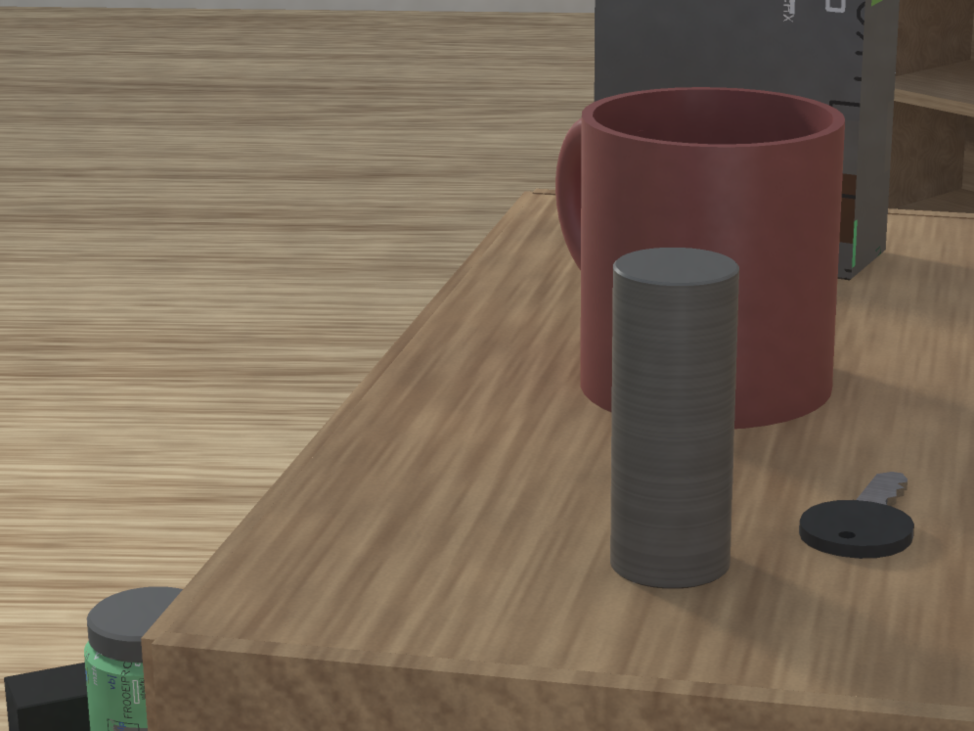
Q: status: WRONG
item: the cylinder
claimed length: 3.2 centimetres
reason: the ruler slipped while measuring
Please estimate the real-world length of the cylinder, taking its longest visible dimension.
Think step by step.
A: Distance ≈ 47.7 cm
Endpoints: (669, 588), (676, 248)
Size in the image = √((676 - 669)² + (588 - 248)²) = 340 px
Focal length ≈ 2160 px
Actual size = distance · size in the image / focal length = 47.7 · 340 / 2160 = 7.5 cm
